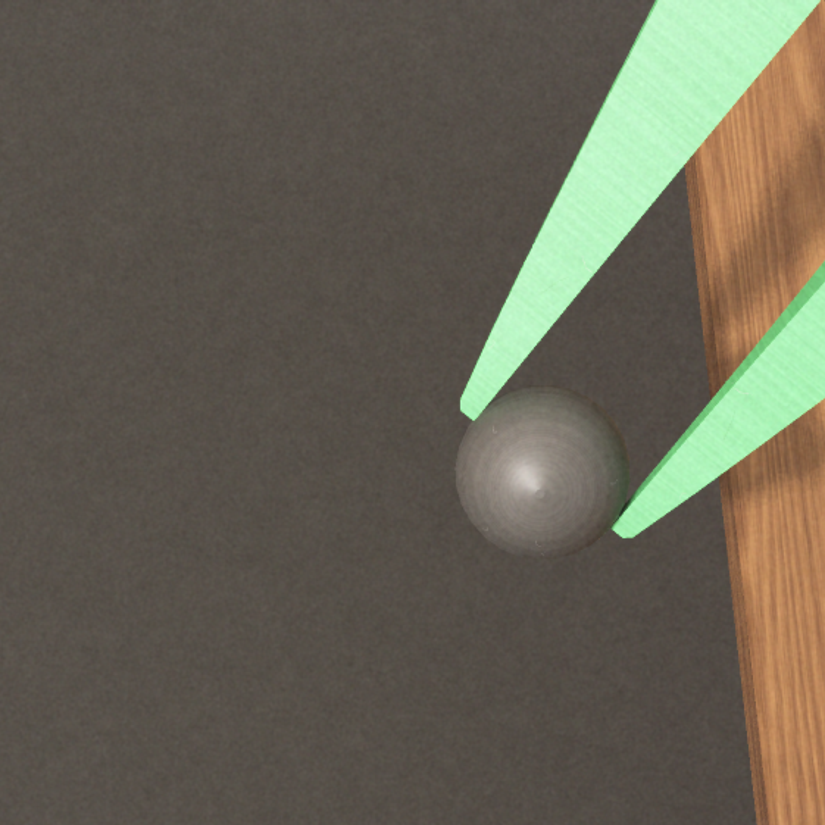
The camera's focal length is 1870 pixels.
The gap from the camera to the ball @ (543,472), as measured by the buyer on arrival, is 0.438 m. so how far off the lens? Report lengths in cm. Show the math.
Distance ≈ 43.8 cm, as given
No estimate is needed, so the answer is 43.8 cm.
